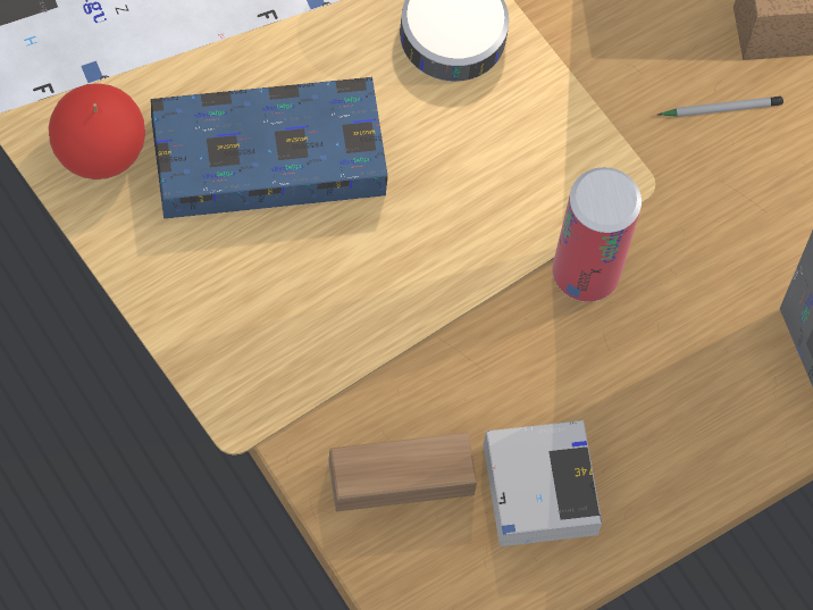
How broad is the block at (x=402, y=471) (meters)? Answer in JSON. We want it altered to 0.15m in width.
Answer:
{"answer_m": 0.05}
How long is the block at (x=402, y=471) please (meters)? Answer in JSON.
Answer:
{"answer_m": 0.11}
